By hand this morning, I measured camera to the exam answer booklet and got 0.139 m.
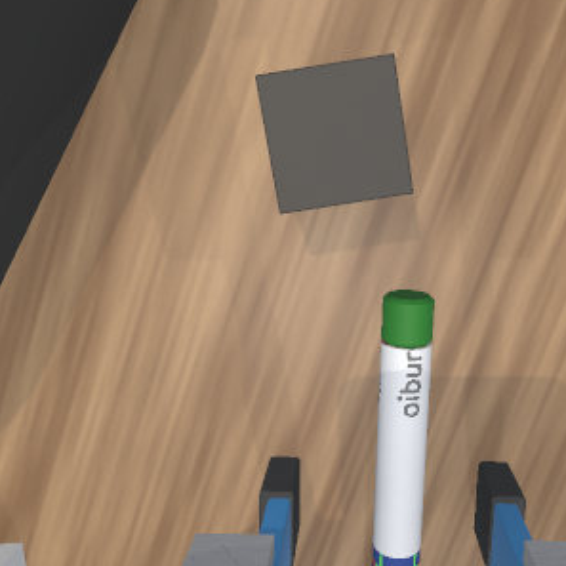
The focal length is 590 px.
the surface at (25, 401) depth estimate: 0.165 m
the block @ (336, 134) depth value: 0.115 m
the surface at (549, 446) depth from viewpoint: 0.152 m
